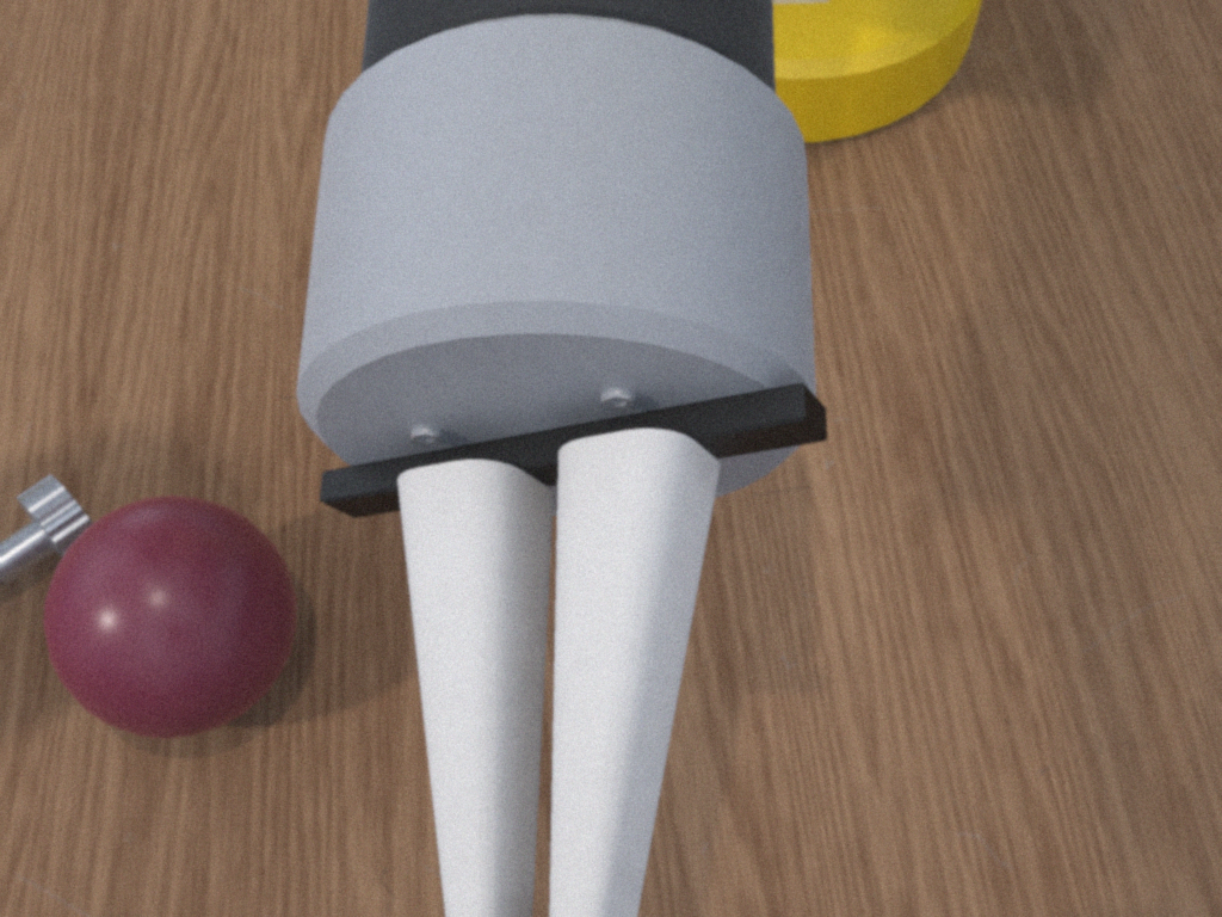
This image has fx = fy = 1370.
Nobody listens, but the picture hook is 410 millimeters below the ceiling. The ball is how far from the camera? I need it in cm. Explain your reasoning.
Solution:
Actual size ≈ 5.4 cm
Endpoints: (58, 673), (283, 560)
Apparent size = √((283 - 58)² + (673 - 560)²) = 252 px
Depth = focal length · actual size / apparent size = 1370 · 5.4 / 252 = 29.4 cm
